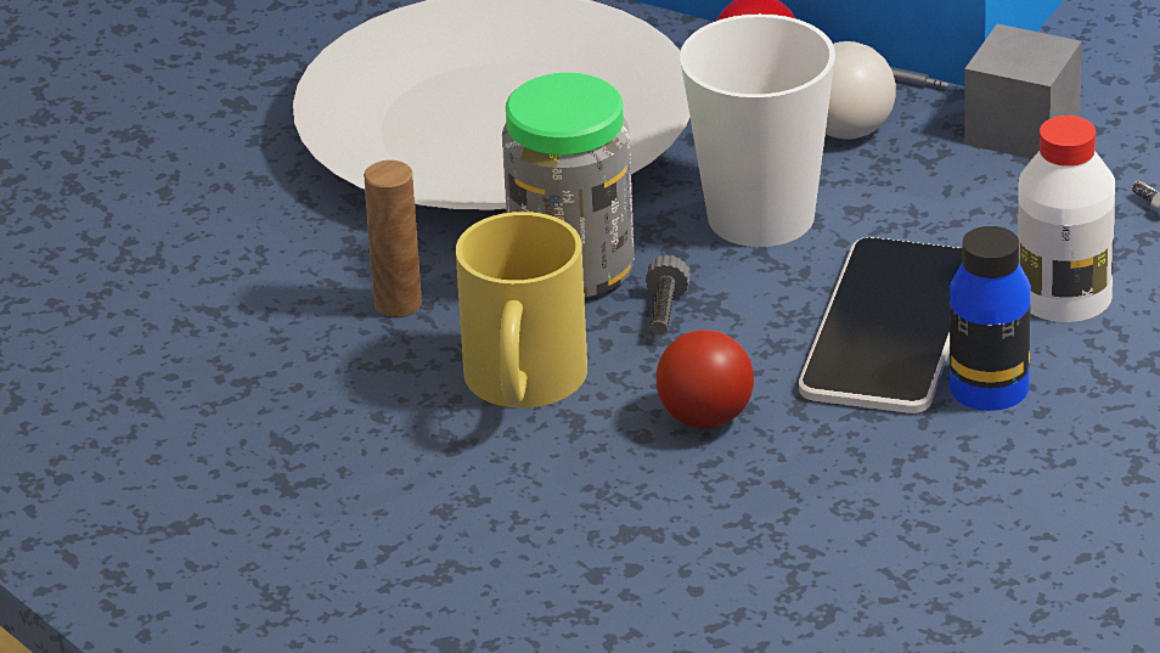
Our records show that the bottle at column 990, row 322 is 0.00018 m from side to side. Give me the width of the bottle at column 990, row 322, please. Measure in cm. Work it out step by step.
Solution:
0.00018 m can't be right, so I'll go by the picture.
Distance from the camera ≈ 251.8 cm
Edges: (950, 318), (1029, 318)
Size in the image = 1029 − 950 = 79 px
Focal length ≈ 4750 px
Physical size = distance from the camera × size in the image ÷ focal length = 251.8 × 79 ÷ 4750 = 4.2 cm
